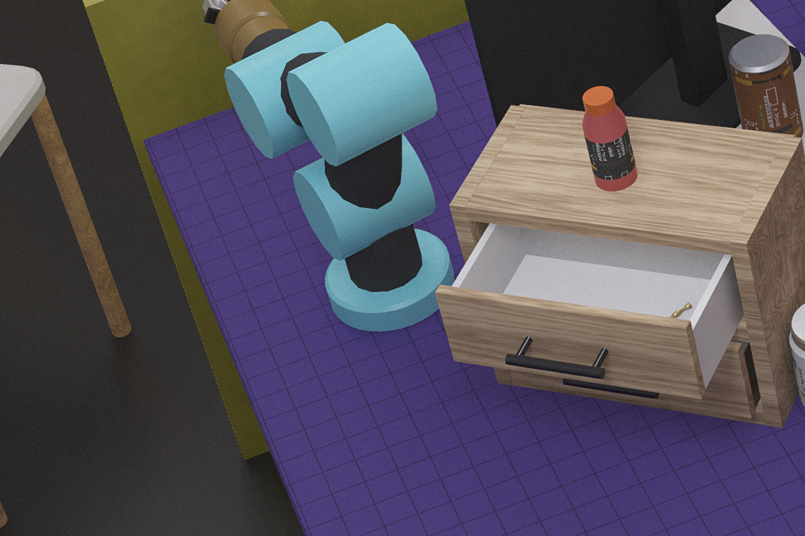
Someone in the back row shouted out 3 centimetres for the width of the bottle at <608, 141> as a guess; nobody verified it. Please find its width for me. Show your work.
Depth: about 307.9 cm
Edge pixels: (586, 143), (628, 133)
Apparent span = sqrt((628 - 586)^2 + (143 - 133)^2) = 43 px
Focal length: about 3170 px
Physical span = depth * apparent span / focal length = 307.9 * 43 / 3170 = 4.2 cm
